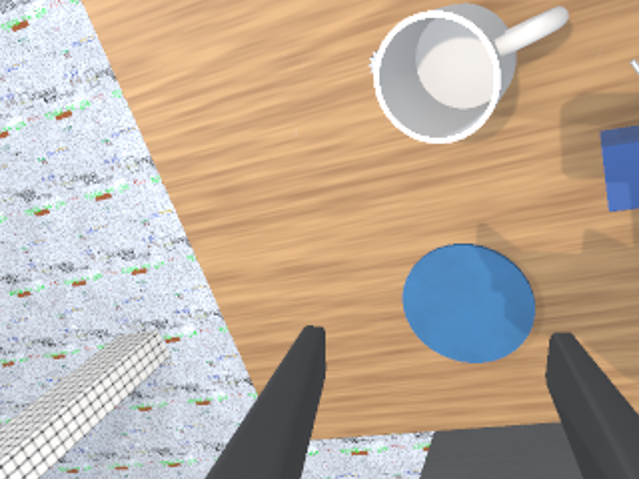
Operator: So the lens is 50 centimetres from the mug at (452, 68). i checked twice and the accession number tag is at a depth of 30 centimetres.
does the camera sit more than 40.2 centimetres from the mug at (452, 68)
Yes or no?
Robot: Yes.
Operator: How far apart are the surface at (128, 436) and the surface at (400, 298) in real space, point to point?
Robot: 203.6 centimetres.
